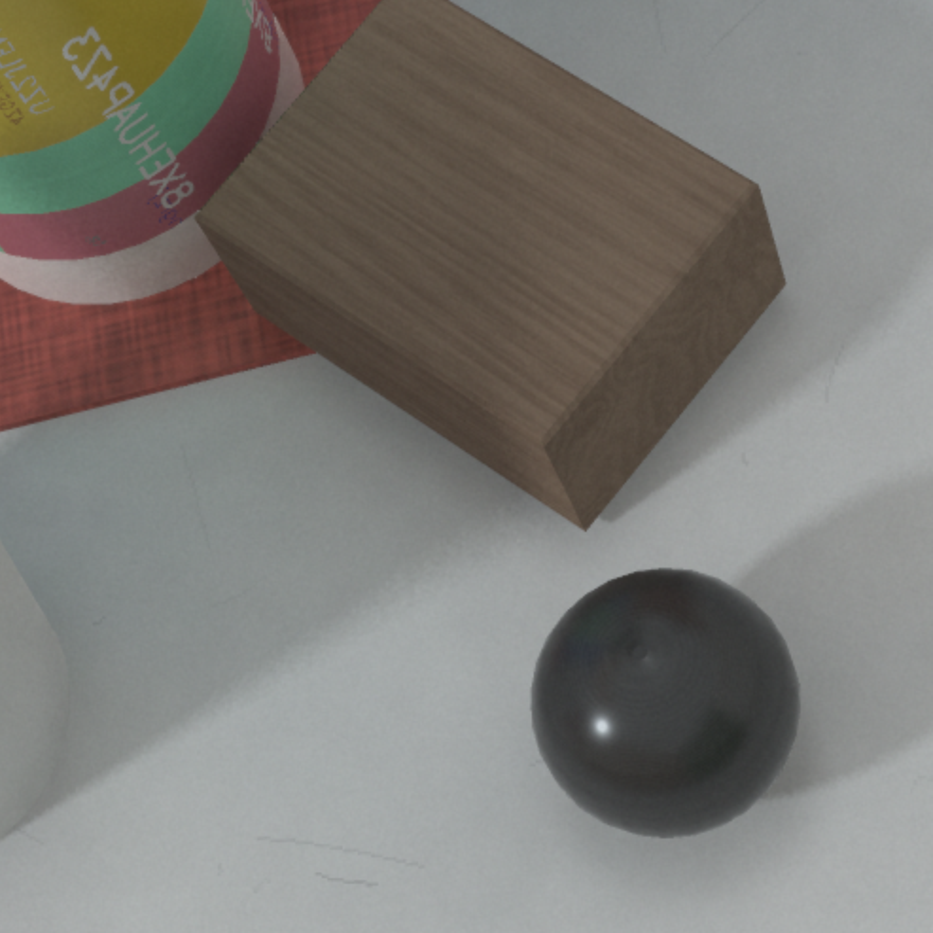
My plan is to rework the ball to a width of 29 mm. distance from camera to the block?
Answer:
The z-distance from the camera to the block is 423 mm.
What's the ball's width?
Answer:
The physical width of the ball comes out to 39 mm.
